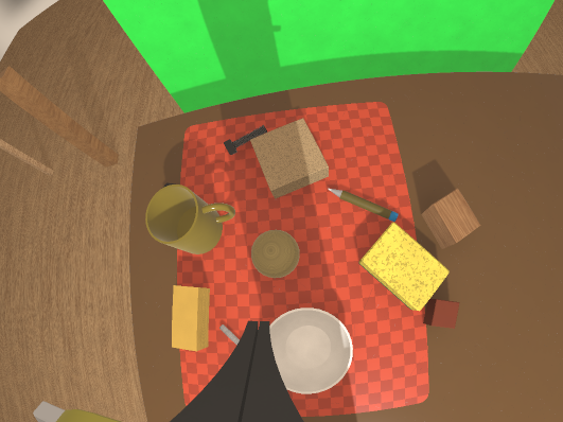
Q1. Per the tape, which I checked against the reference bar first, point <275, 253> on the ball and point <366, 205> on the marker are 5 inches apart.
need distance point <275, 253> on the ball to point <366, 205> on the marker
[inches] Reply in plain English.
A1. Straight line: 5 inches.

